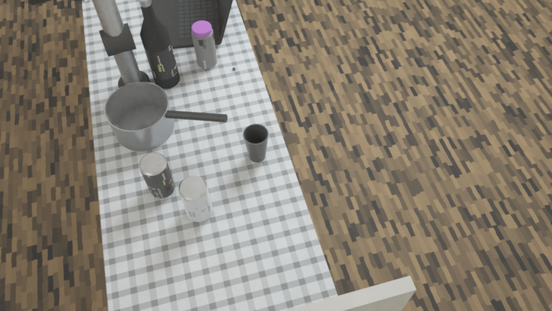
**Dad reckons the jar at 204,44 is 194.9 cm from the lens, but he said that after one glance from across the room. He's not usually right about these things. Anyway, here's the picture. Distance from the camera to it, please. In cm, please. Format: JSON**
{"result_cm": 141.2}

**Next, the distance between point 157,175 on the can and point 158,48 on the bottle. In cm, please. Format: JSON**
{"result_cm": 37.4}

